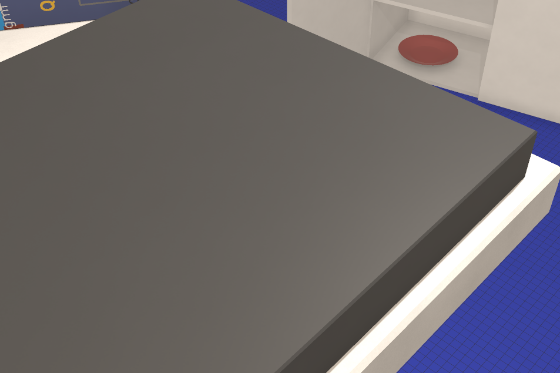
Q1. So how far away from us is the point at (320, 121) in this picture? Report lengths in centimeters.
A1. 29.6 cm or so.

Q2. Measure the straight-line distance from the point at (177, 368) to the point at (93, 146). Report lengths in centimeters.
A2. Close to 11.4 cm.

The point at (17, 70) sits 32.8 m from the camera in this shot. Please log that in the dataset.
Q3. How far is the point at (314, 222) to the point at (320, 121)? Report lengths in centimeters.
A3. roughly 6.1 cm

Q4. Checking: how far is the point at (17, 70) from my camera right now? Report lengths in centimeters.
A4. It looks closer to 32.8 cm, so I'd double-check that 32.8 m.

